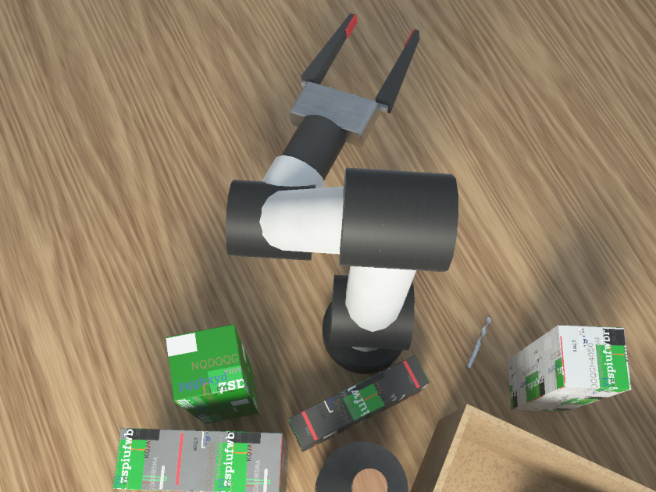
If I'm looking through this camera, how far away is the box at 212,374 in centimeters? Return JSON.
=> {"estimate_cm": 68.1}
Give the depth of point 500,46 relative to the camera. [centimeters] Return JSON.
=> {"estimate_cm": 111.1}
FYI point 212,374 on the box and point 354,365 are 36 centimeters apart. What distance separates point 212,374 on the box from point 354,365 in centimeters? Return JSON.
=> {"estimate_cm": 36}
